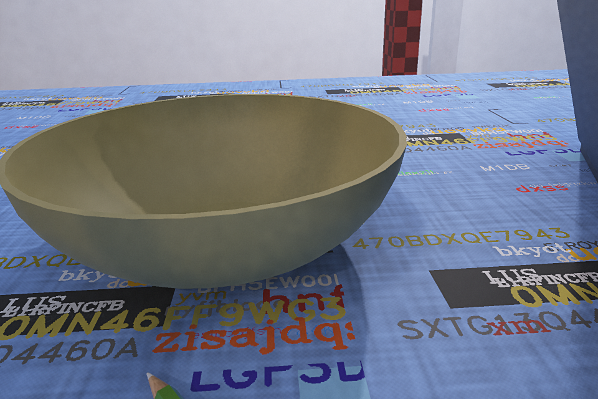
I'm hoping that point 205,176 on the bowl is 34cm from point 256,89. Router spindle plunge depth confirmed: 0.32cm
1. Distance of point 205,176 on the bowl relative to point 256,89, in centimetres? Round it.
32cm
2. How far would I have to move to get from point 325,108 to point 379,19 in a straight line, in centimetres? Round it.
230cm
